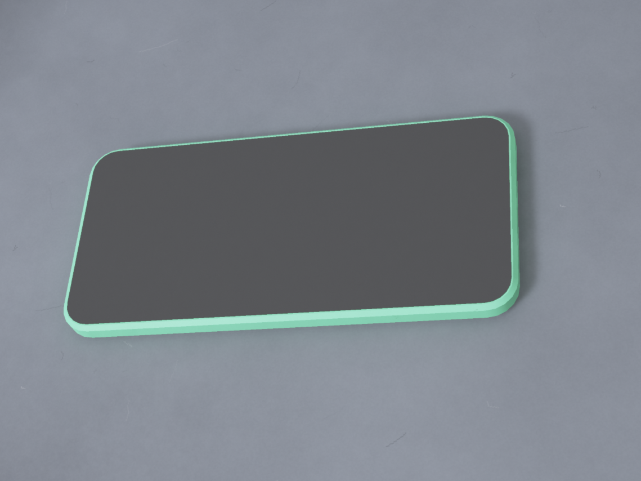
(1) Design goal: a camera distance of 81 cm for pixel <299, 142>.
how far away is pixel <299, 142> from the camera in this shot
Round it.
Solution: 43 cm
